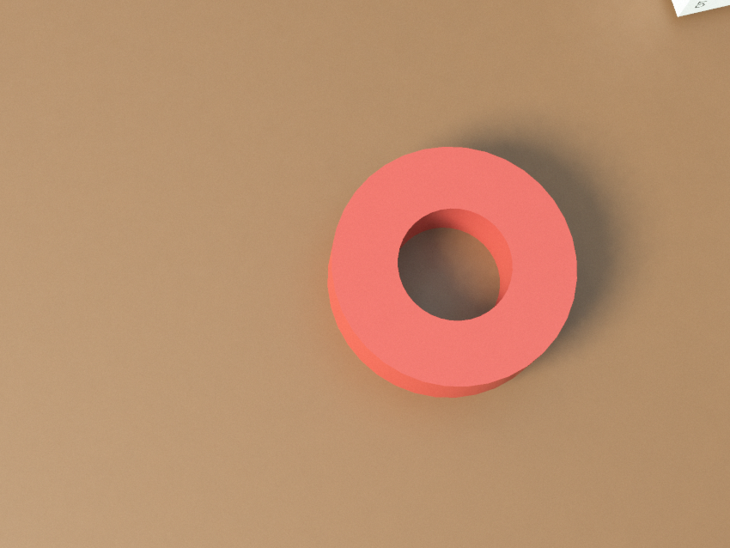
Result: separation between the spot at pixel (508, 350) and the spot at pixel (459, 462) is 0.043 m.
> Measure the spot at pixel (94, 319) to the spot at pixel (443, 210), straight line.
Approximately 0.123 m.
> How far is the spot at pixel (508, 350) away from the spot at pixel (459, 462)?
0.043 m.
